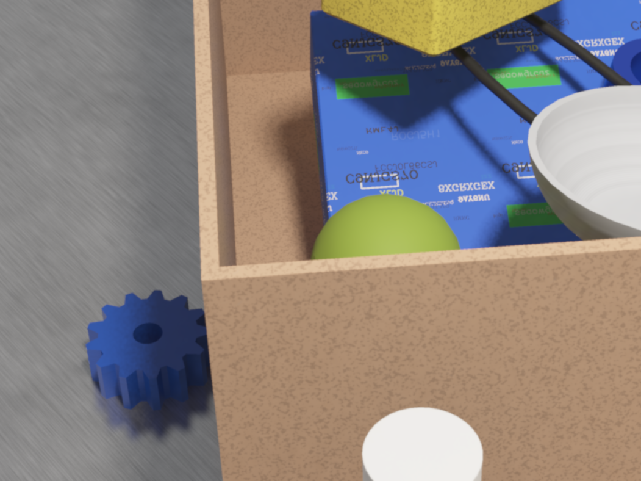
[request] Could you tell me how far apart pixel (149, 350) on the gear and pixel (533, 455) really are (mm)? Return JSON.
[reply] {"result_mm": 243}
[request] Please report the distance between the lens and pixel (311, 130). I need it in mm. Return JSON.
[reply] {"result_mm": 853}
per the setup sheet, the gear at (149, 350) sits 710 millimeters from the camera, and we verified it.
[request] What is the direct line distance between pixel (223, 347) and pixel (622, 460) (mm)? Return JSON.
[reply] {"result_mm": 147}
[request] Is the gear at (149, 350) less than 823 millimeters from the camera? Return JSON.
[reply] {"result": true}
